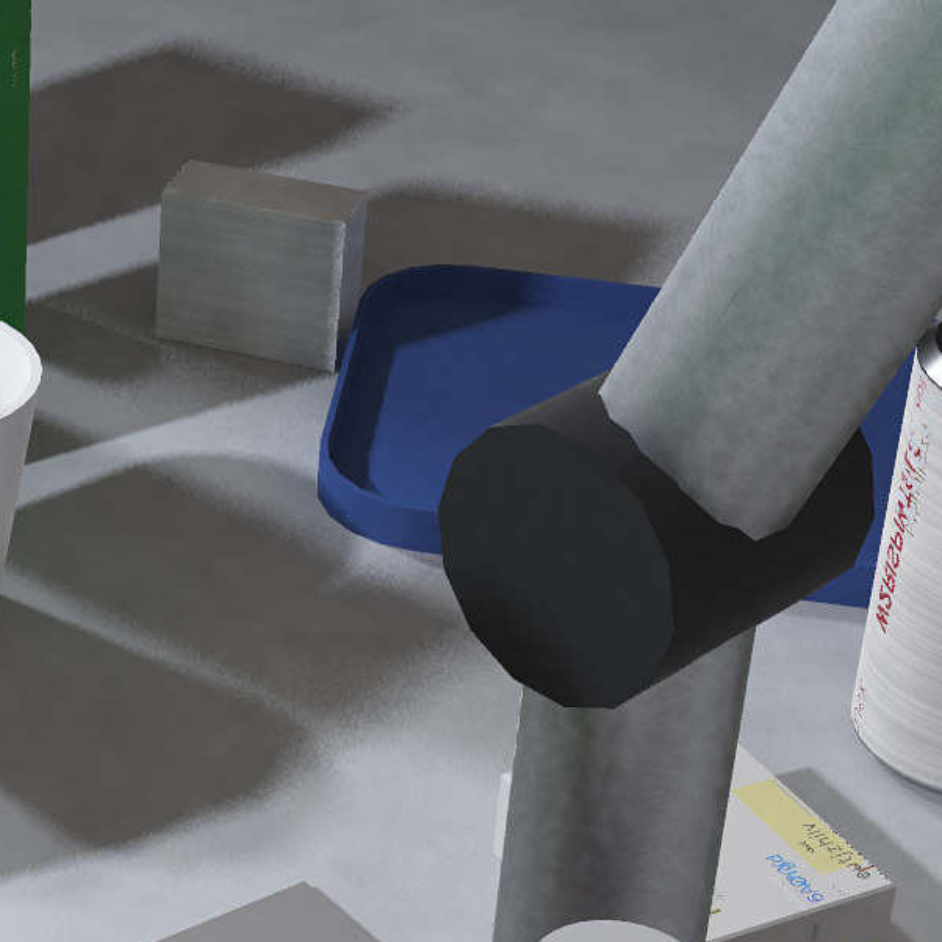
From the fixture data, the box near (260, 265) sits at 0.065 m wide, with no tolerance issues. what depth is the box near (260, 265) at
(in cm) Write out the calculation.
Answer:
Physical size = 6.5 cm, as given
Endpoints: (160, 247), (358, 283)
Size in pixels = √((358 - 160)² + (283 - 247)²) = 201 px
Focal length ≈ 3310 px
Depth = focal length × physical size / size in pixels = 3310 × 6.5 / 201 = 107.0 cm
